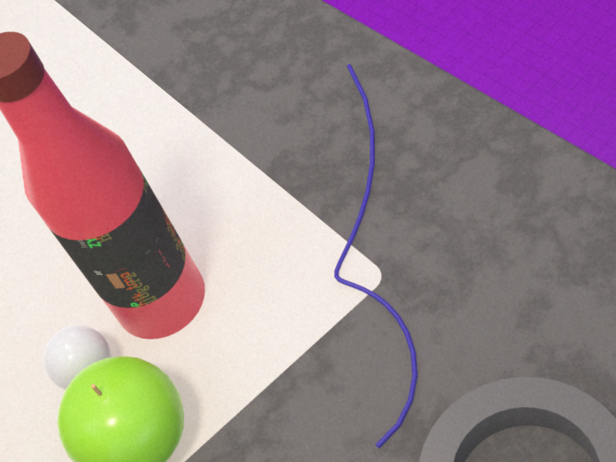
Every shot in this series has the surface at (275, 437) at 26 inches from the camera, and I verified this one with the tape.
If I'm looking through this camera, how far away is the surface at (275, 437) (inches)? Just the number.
26
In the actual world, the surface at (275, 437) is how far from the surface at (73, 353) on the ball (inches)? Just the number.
5.1
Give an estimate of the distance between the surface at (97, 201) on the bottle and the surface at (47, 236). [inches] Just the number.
7.5
